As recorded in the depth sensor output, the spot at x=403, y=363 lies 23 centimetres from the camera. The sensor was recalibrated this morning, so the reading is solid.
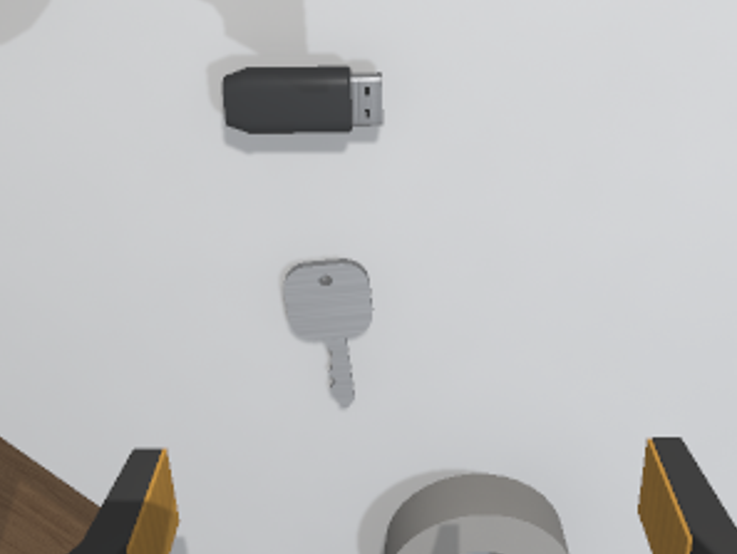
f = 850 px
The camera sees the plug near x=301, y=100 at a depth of 18.5 centimetres.
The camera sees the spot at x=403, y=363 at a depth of 23 centimetres.
